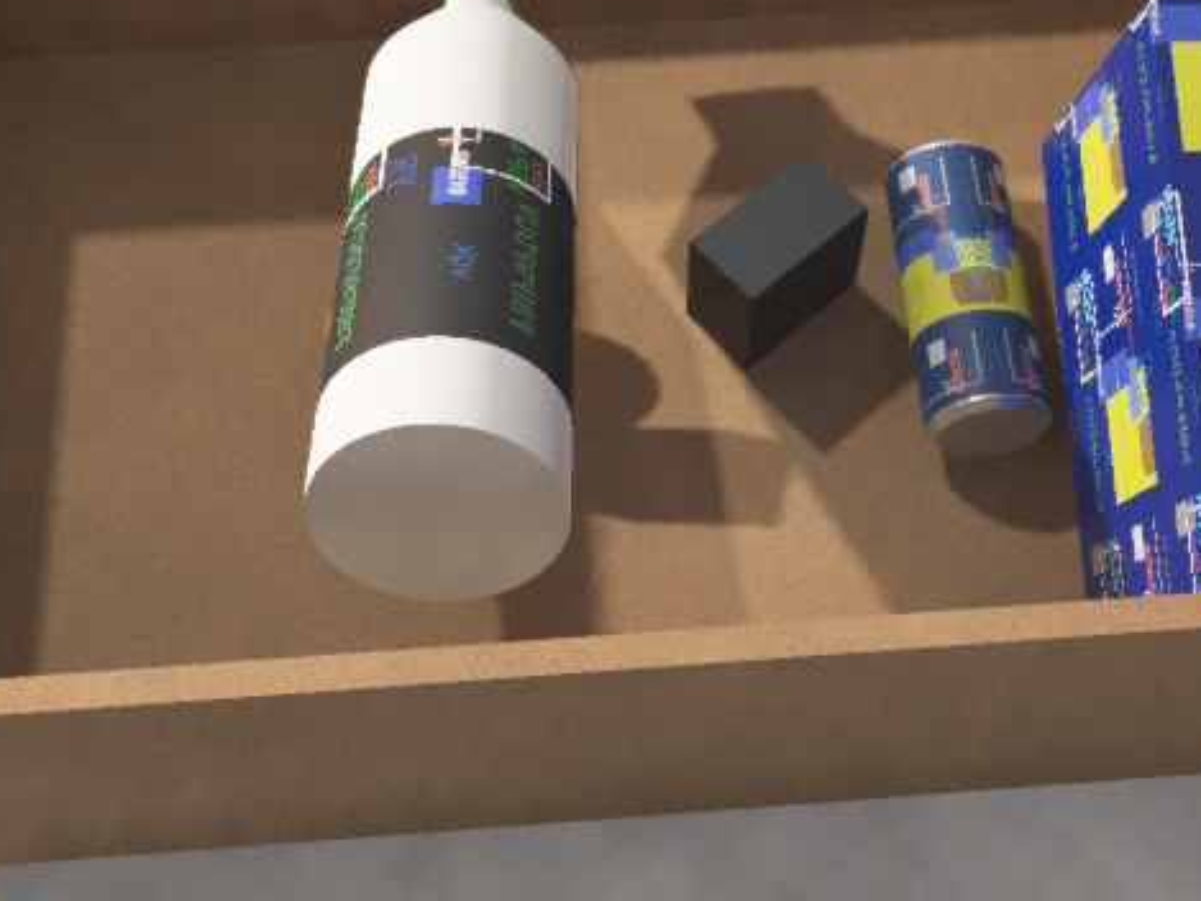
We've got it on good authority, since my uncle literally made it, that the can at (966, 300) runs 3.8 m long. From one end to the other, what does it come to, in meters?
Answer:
3.8 m can't be right. It looks like about 0.138 m.
